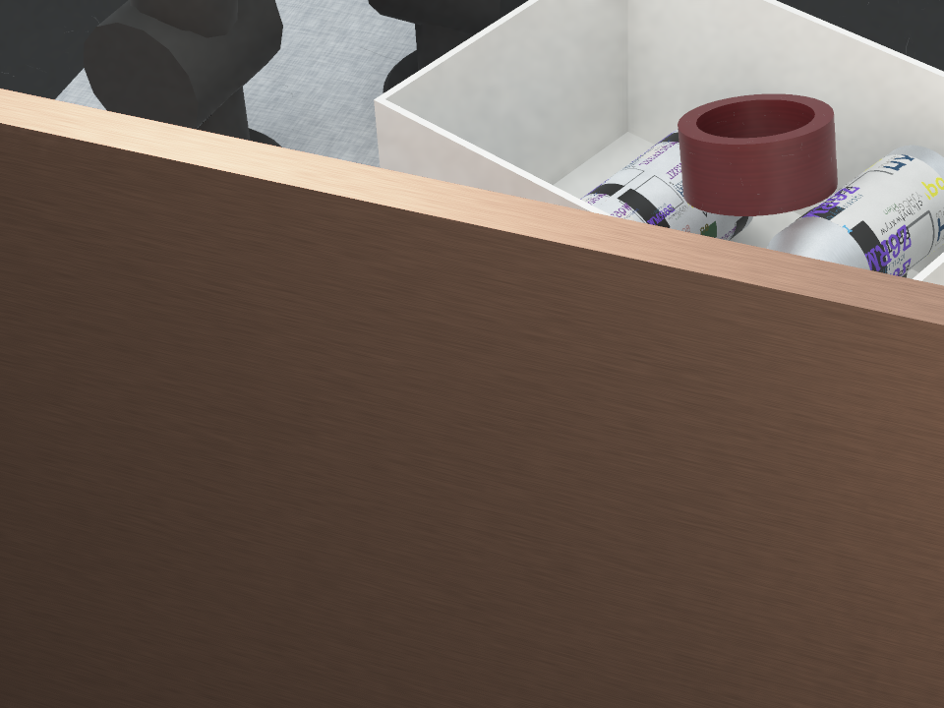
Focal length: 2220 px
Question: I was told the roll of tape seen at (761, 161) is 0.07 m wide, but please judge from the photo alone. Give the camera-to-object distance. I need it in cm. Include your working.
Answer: Real size ≈ 9.8 cm
Endpoints: (680, 161), (835, 148)
Apparent size = √((835 − 680)² + (161 − 148)²) = 156 px
Depth = focal length × real size / apparent size = 2220 × 9.8 / 156 = 139.5 cm
